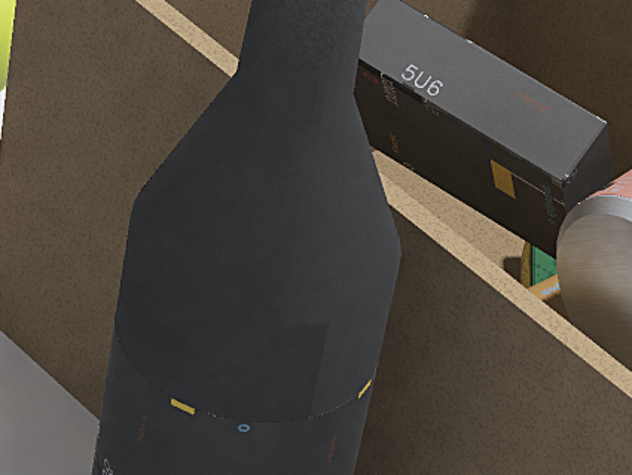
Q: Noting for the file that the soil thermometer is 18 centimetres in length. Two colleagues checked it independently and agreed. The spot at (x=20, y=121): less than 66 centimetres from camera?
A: No.
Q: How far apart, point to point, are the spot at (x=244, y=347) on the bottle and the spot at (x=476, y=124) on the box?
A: 18 centimetres.
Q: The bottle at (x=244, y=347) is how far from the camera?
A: 82.9 centimetres.
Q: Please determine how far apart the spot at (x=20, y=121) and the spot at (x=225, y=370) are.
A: 22.2 centimetres.
